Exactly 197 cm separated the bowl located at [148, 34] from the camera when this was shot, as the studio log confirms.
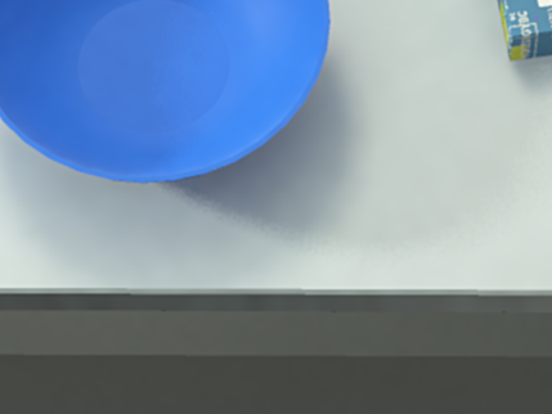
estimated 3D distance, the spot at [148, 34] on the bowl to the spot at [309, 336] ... 47 cm
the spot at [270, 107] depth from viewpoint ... 192 cm
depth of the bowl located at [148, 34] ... 197 cm
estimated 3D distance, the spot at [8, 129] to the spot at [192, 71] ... 12 cm
